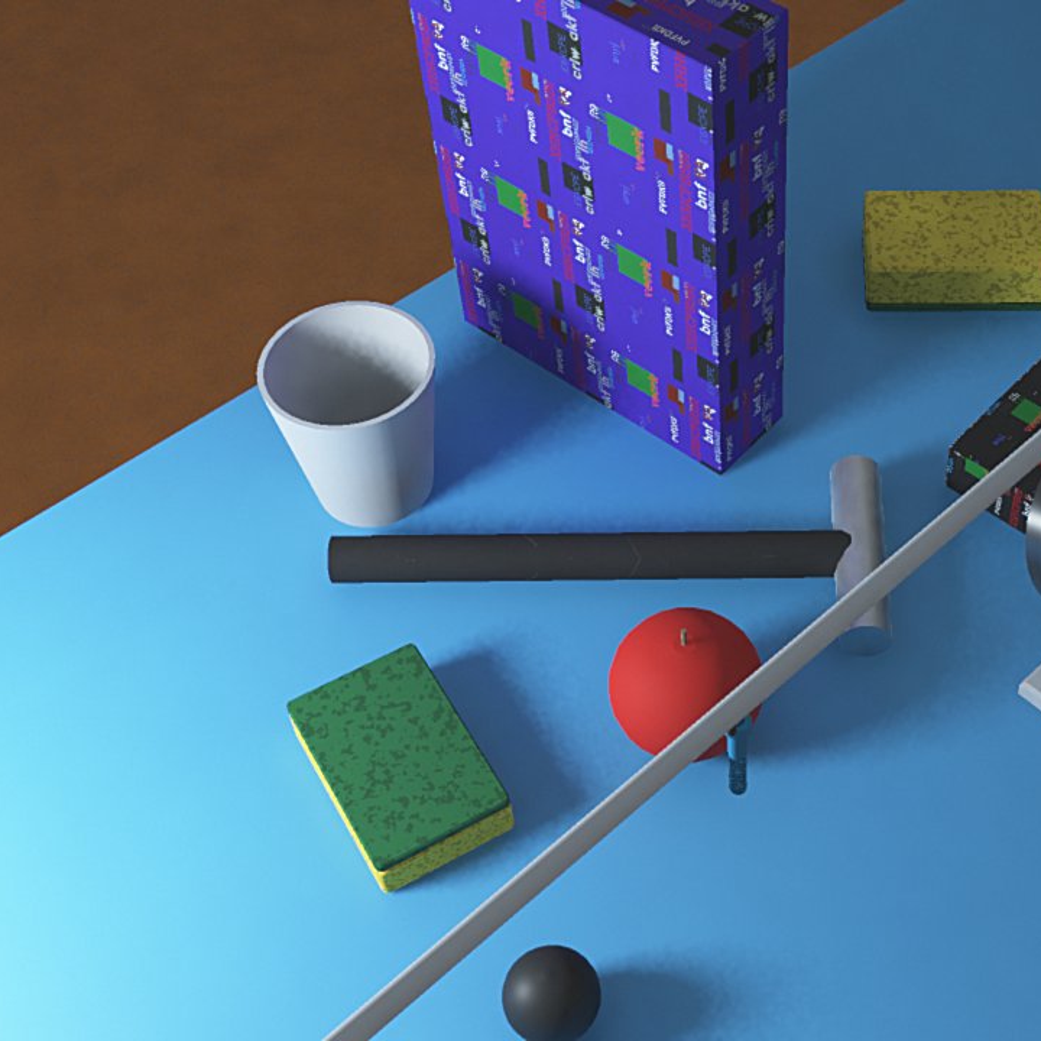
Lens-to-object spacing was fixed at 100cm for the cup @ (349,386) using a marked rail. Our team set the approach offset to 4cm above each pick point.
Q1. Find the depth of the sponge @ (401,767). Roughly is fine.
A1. 87cm.

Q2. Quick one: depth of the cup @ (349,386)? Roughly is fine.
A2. 100cm.

